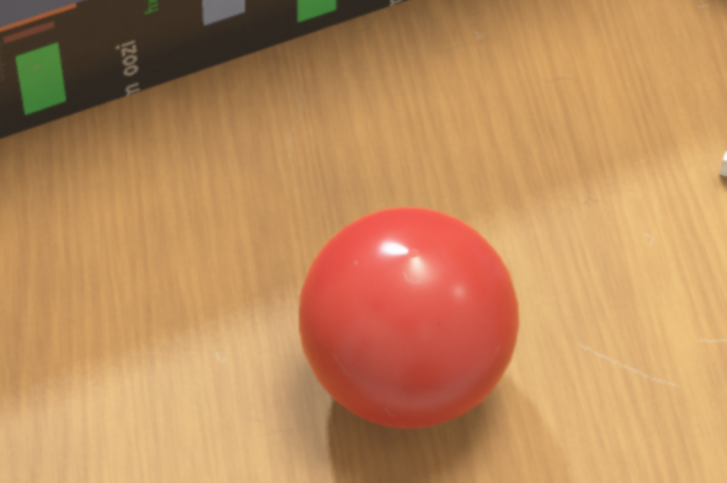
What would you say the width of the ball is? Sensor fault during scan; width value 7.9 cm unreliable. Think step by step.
Distance: about 38.2 cm
Edge pixels: (330, 395), (486, 240)
Size in pixels = sqrt((486 - 330)^2 + (395 - 240)^2) = 220 px
Focal length: about 2010 px
Real size = distance * size in pixels / focal length = 38.2 * 220 / 2010 = 4.2 cm
